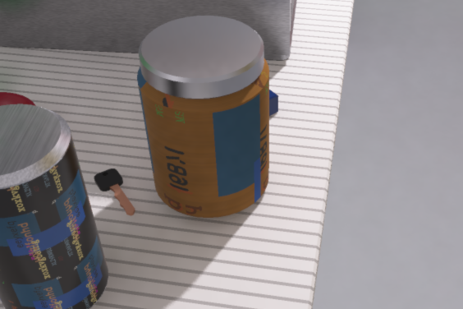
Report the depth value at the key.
46.2 cm
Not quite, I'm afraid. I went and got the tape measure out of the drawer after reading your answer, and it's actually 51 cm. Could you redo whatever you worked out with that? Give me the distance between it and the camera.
51 cm
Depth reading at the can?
35.3 cm
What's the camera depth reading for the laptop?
61.4 cm
